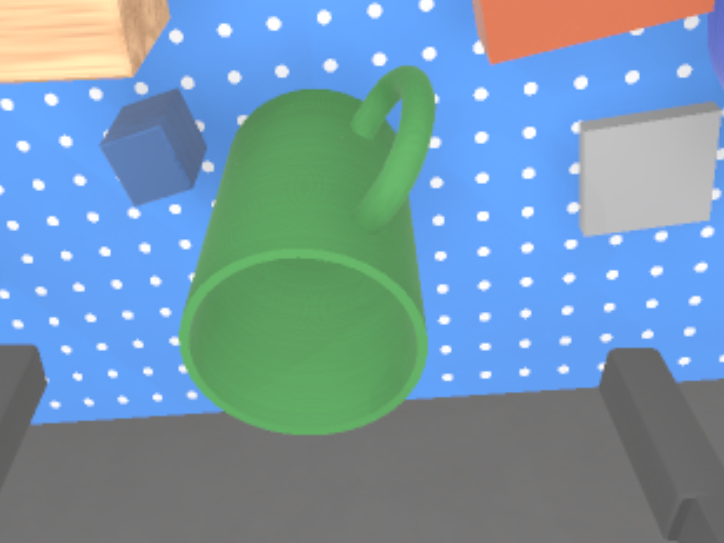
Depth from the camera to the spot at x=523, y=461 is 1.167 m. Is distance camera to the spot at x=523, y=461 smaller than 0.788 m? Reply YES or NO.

NO

